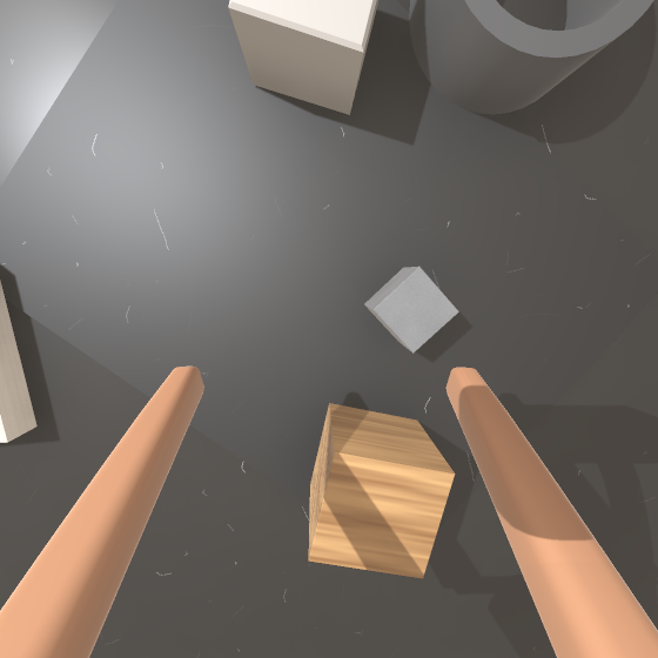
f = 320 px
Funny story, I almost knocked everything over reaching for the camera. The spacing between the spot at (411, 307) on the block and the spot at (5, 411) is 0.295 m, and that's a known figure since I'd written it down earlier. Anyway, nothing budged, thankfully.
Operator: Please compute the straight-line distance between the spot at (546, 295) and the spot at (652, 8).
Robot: Straight line: 0.21 m.
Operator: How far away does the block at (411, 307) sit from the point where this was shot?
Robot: It's 0.213 m away.
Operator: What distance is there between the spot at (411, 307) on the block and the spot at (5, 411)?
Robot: Based on your figure, 0.295 m.
